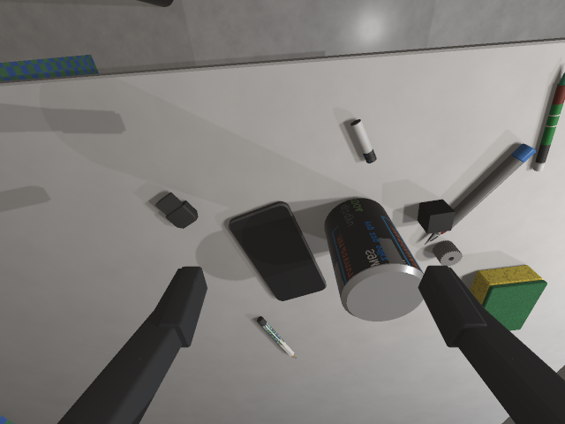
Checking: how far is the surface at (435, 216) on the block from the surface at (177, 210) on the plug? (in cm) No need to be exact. 28 centimetres
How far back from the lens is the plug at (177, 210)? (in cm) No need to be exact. 29 centimetres
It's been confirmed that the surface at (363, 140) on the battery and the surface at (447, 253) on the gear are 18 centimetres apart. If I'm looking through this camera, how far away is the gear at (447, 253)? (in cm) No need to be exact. 31 centimetres
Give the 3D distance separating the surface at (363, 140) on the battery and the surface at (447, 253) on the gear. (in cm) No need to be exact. 18 centimetres
